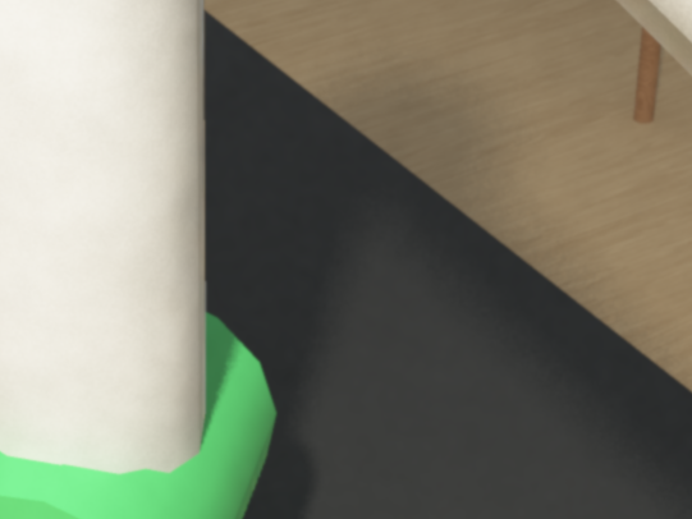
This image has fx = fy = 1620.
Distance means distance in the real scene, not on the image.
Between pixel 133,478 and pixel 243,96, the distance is 570 mm.
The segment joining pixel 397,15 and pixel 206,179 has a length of 1620 mm.
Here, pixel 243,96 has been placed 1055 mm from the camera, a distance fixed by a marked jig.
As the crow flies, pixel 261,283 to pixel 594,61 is 1613 mm.
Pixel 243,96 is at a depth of 1055 mm.
